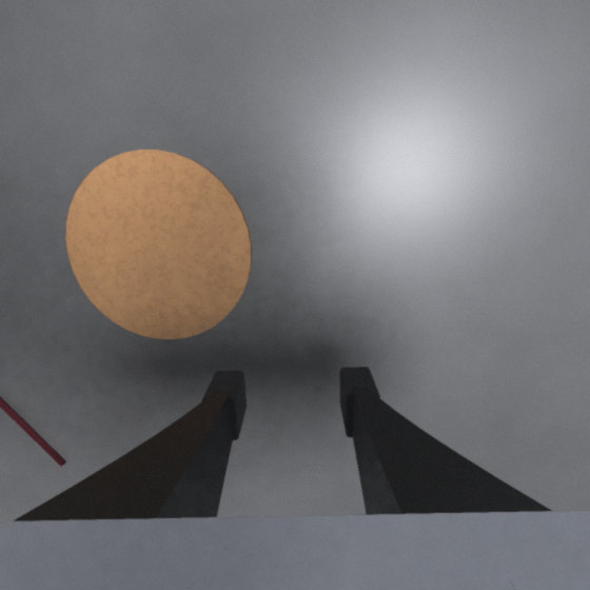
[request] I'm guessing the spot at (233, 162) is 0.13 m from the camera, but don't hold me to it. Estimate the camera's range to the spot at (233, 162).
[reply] approximately 0.167 m
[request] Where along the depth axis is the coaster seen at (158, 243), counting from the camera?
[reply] approximately 0.175 m
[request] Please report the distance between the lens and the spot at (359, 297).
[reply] approximately 0.178 m
